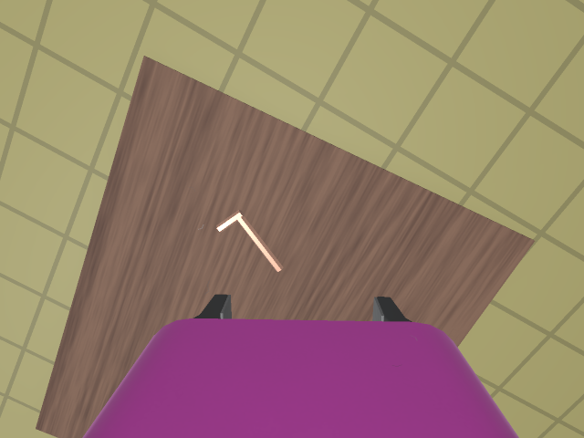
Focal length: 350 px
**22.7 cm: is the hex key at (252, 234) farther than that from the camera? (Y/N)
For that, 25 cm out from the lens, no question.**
Y.

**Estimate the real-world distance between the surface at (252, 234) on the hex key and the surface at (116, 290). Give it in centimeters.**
Straight line: 12.2 cm.

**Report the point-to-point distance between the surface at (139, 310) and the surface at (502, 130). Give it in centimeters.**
Straight line: 29.4 cm.

